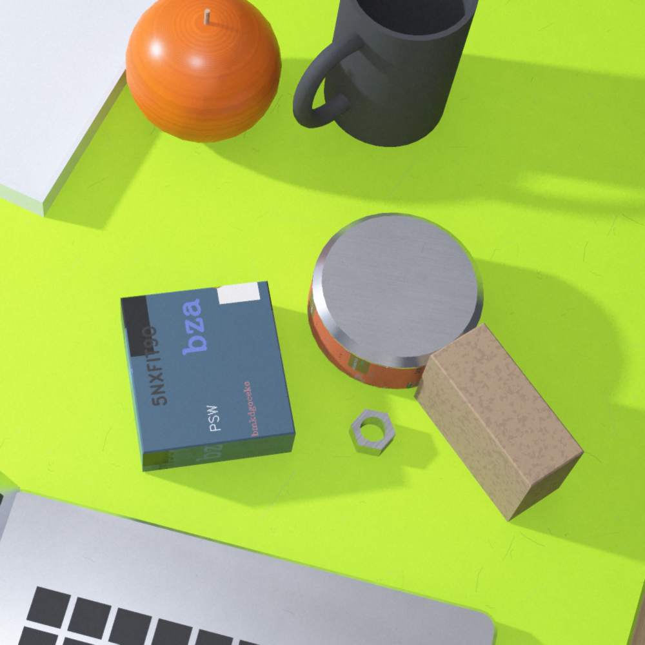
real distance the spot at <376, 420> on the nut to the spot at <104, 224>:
17.3 cm.
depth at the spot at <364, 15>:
79.1 cm.
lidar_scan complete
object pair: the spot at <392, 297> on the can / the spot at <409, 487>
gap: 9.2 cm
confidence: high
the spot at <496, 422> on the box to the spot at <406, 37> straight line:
18.8 cm.
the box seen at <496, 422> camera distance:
75.6 cm.
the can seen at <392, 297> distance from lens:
79.6 cm.
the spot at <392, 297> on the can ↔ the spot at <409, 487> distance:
9.2 cm.
